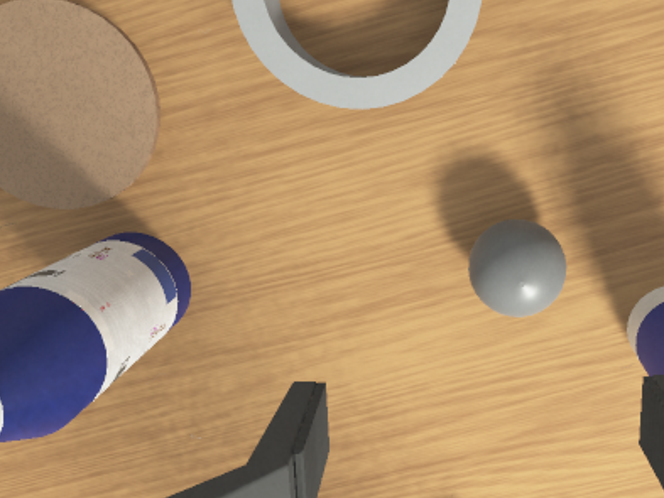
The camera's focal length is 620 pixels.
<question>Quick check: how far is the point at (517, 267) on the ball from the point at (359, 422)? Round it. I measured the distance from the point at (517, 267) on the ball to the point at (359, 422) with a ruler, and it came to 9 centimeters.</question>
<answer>9 centimeters</answer>
